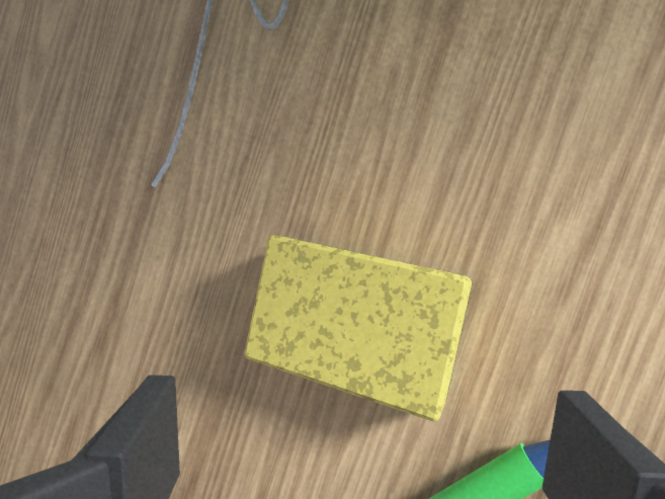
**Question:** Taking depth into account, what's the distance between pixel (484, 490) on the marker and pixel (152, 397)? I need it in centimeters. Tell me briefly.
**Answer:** Looks like 15.6 centimetres.

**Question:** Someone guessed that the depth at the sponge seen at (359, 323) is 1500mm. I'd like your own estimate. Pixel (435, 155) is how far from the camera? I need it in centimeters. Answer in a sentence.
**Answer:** It's roughly 22 centimetres from the lens.

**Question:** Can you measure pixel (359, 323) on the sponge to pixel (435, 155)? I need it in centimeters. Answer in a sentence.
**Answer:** It's about 8.9 centimetres.

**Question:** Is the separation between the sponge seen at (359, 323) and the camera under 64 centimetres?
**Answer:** Yes.

